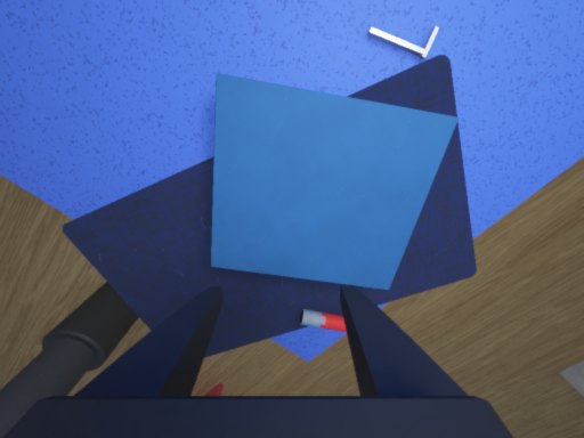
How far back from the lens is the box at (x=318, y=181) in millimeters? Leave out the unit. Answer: 219
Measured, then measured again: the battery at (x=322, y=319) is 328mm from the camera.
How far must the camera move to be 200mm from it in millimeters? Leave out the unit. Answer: 128
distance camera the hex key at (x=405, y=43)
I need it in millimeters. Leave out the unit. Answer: 212
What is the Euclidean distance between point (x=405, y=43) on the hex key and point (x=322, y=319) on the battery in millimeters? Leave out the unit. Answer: 327
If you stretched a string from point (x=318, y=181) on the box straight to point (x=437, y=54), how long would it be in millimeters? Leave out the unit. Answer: 164
